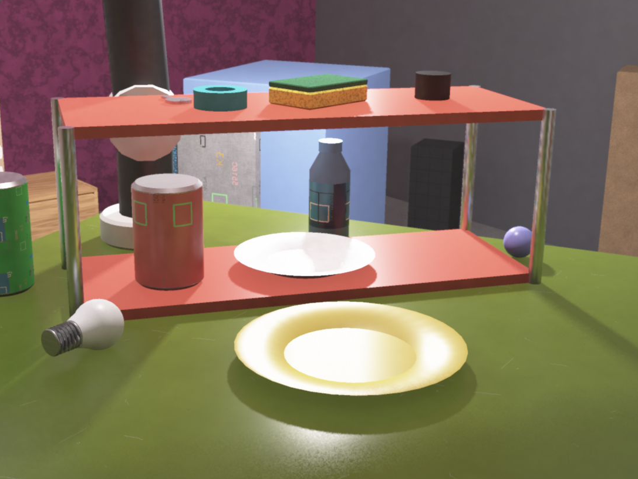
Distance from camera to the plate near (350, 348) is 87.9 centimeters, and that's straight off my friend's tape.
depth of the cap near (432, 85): 105.8 centimeters
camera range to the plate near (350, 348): 87.9 centimeters
